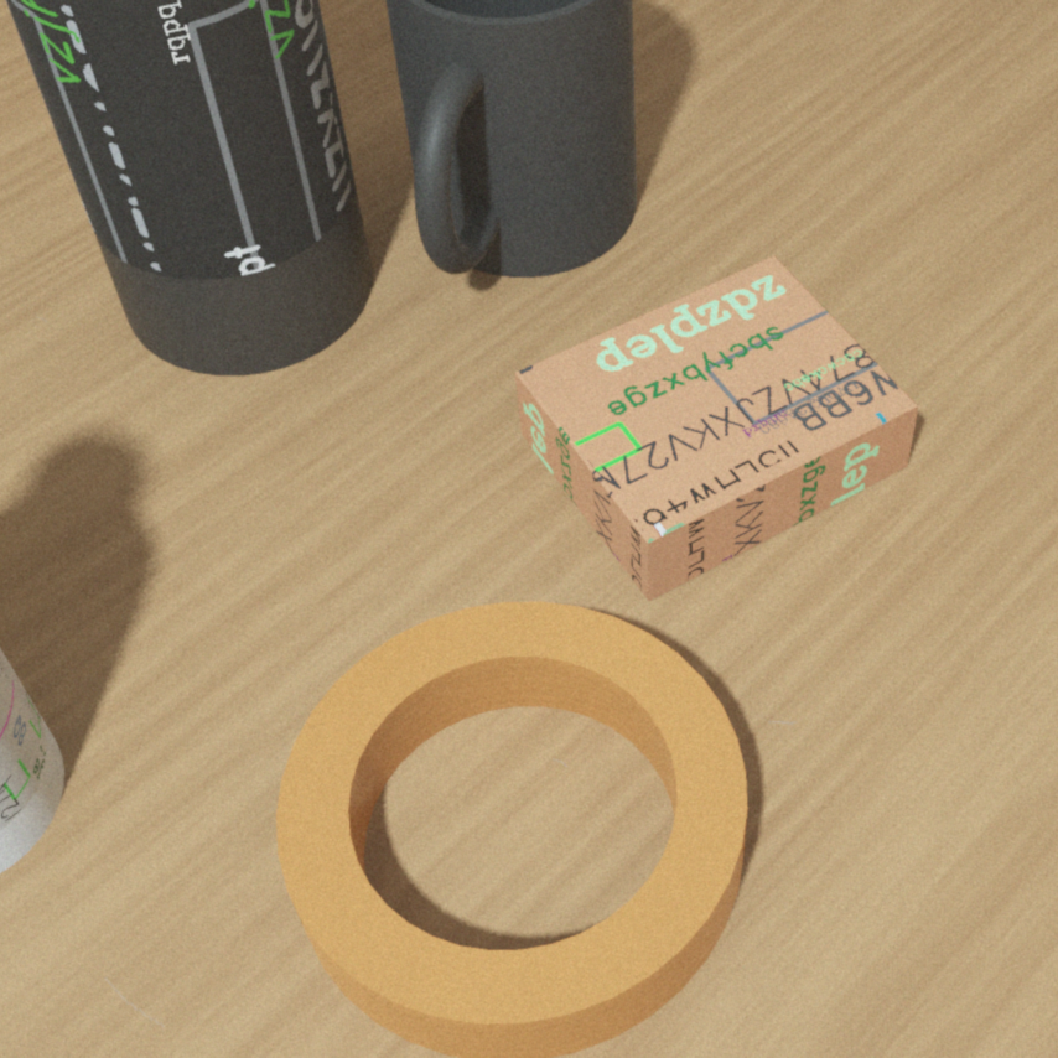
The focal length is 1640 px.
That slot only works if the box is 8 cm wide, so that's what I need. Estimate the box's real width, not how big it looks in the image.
That'd be about 9.2 cm.
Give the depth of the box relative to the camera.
The box sits about 44.5 cm away.
